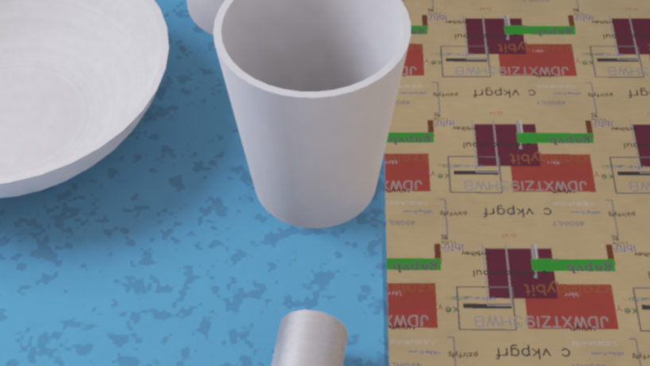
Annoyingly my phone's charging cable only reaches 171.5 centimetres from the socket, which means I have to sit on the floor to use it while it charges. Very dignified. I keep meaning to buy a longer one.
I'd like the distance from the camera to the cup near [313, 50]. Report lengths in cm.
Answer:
Around 55.2 centimetres.
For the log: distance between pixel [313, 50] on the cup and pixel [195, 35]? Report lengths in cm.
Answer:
Around 10.1 centimetres.
